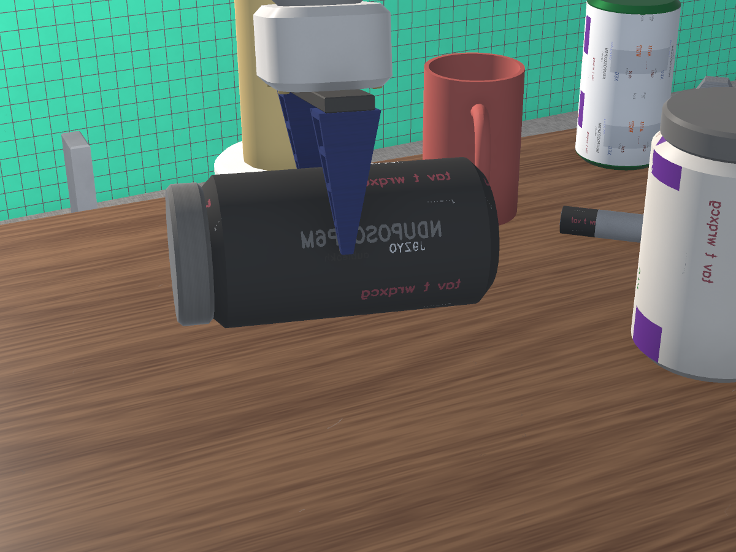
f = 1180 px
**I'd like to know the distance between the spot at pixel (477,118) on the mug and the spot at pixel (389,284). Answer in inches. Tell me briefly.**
Roughly 9.8 in.

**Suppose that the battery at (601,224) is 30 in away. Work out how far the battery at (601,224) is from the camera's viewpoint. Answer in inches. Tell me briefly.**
30 in, as you mentioned.

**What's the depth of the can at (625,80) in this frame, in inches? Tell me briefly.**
33.2 in.

